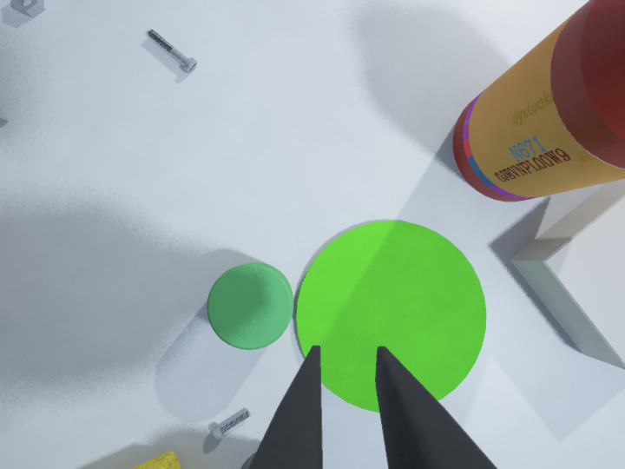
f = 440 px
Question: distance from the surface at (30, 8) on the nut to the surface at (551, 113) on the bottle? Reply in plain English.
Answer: Around 25 cm, point to point.

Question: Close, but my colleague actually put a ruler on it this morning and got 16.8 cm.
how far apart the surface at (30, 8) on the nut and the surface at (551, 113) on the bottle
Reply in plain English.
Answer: It's 16.8 cm, as stated.

